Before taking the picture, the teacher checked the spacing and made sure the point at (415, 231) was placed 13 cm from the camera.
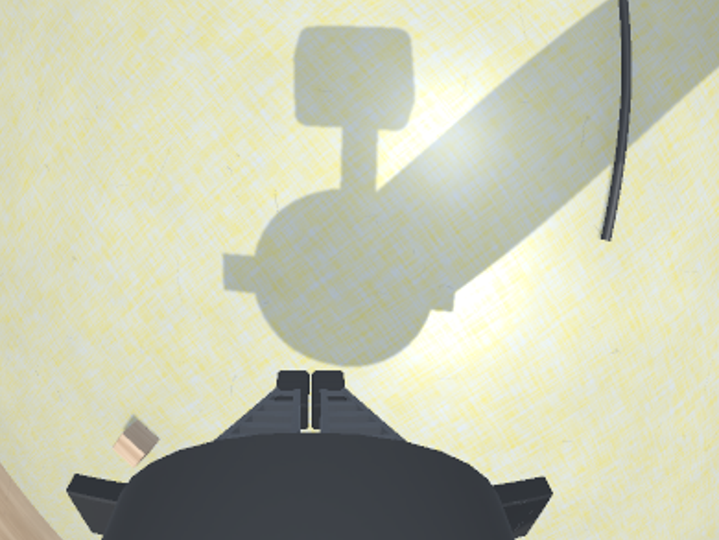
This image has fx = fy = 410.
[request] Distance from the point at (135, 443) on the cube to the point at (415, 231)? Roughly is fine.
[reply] 14 cm
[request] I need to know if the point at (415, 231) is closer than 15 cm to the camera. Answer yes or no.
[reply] Yes
